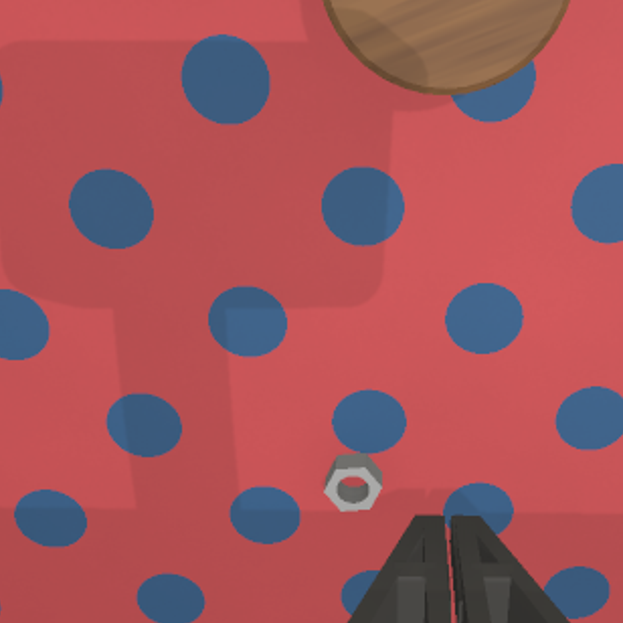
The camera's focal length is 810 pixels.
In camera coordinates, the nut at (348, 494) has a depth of 15.8 cm.
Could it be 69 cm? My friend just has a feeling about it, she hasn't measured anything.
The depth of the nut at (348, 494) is 15.8 cm.
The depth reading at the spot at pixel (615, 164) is 12.9 cm.
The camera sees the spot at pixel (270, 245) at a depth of 14.1 cm.
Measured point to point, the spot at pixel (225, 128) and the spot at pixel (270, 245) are 2.1 cm apart.
